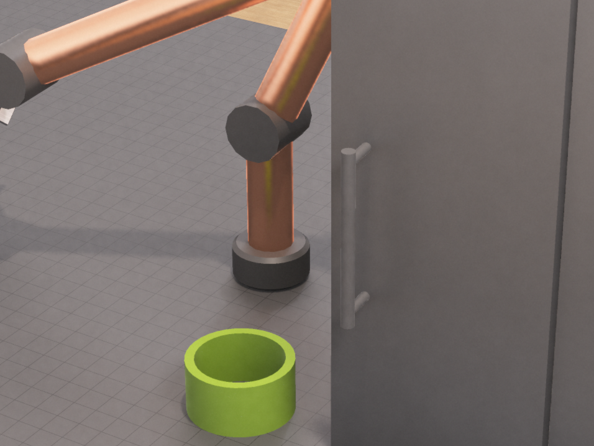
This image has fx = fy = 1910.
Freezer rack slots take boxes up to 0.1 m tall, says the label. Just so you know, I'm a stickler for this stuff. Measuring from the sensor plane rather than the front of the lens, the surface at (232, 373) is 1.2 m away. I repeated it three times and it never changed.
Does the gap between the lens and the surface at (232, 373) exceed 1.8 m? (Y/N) N.
